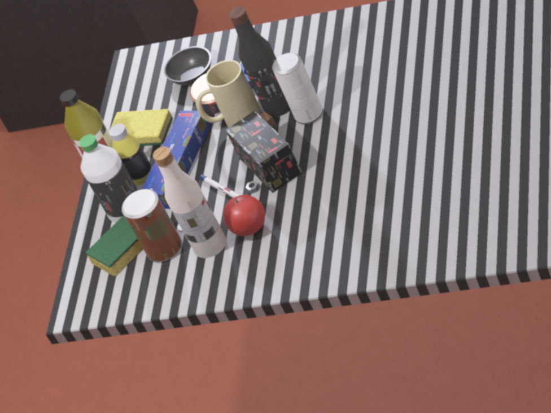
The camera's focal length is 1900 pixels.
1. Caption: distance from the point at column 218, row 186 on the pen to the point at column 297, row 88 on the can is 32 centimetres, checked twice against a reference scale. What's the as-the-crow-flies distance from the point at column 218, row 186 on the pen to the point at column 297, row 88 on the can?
32 centimetres
